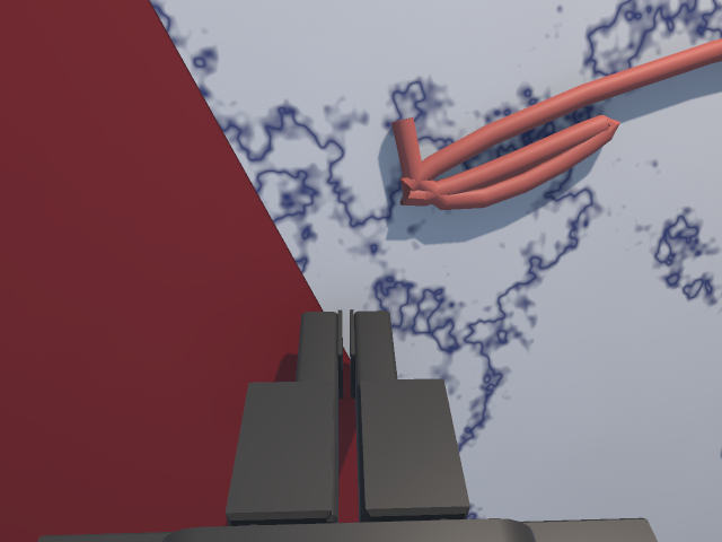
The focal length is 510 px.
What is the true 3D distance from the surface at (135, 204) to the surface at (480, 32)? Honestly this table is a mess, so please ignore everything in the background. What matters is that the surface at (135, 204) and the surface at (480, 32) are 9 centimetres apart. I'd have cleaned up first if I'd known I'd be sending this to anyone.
I'll go with the given 9 centimetres.
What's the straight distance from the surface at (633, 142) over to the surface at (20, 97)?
It comes to 15 centimetres.
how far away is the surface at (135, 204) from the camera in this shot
12 centimetres.
